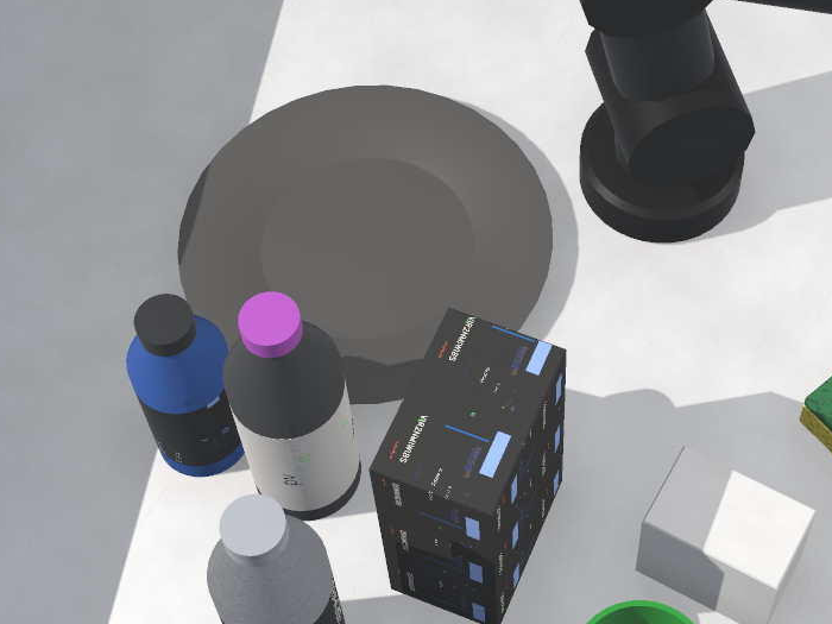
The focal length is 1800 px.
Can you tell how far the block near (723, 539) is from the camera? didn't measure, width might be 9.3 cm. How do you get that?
Physical span ~ 8.1 cm
Endpoints: (652, 504), (792, 574)
Apparent span = sqrt((792 - 652)**2 + (574 - 504)**2) = 157 px
Distance = focal length * physical span / apparent span = 1800 * 8.1 / 157 = 92.9 cm
